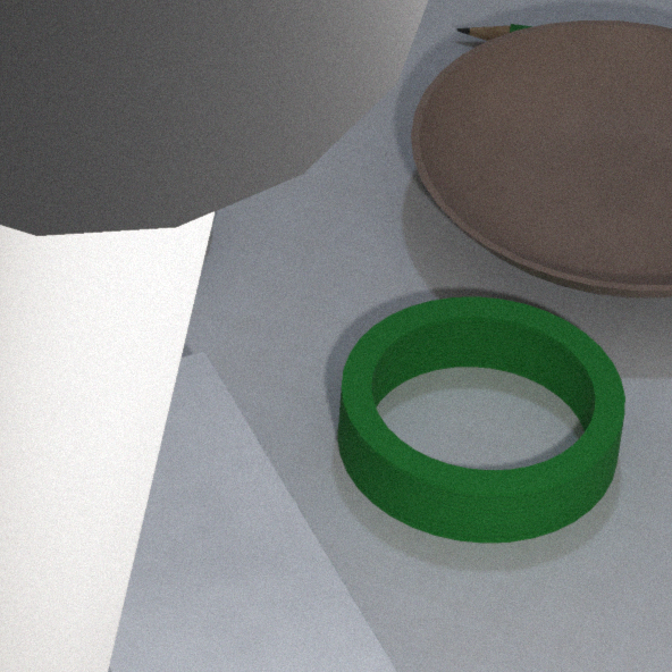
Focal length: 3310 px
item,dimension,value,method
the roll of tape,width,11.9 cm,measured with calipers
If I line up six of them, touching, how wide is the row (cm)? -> 71.4 centimetres
